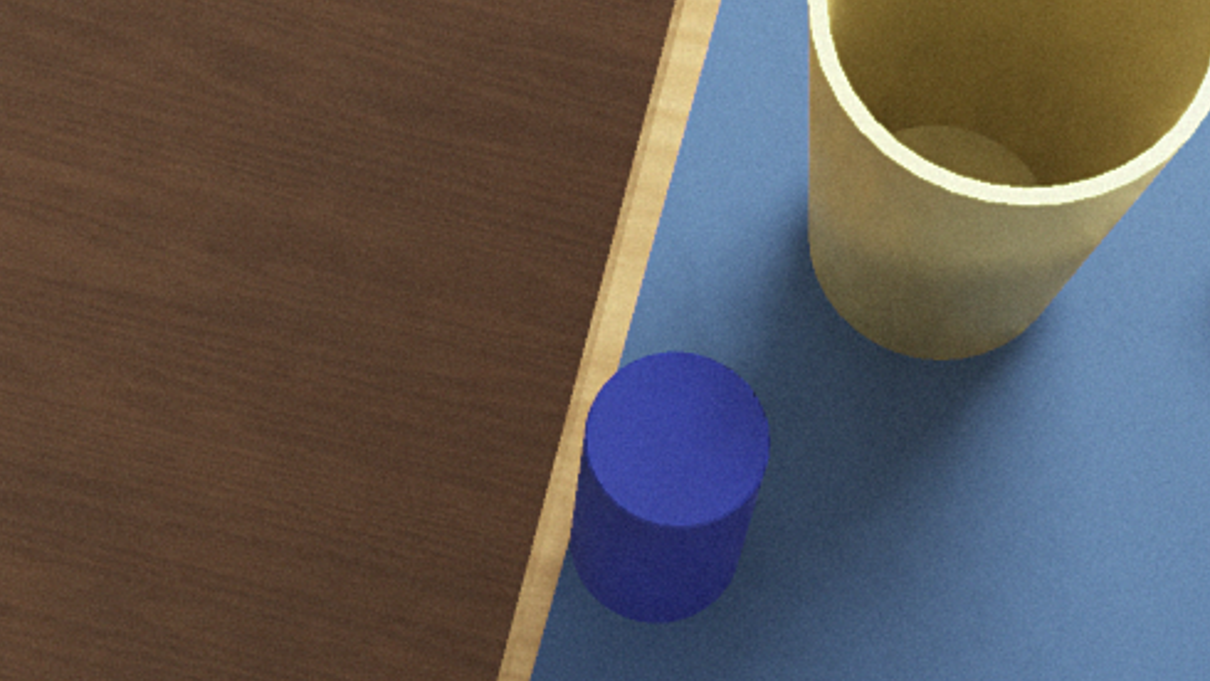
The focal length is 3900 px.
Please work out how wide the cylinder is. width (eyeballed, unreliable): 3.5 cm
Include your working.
Depth ~ 70.4 cm
Opposite edges: (579, 470), (753, 504)
Size in the image = sqrt((753 - 579)**2 + (504 - 470)**2) = 177 px
True size = depth * size in the image / focal length = 70.4 * 177 / 3900 = 3.2 cm
